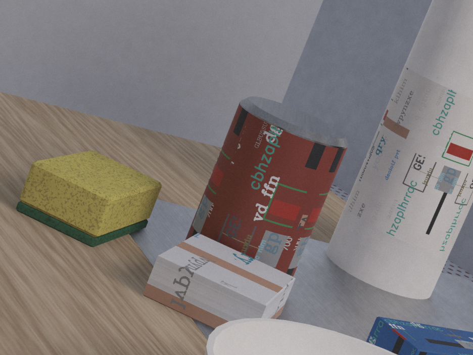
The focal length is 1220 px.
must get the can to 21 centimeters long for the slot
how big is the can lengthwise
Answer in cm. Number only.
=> 10.2
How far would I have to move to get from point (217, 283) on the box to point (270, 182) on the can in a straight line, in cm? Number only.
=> 9.4
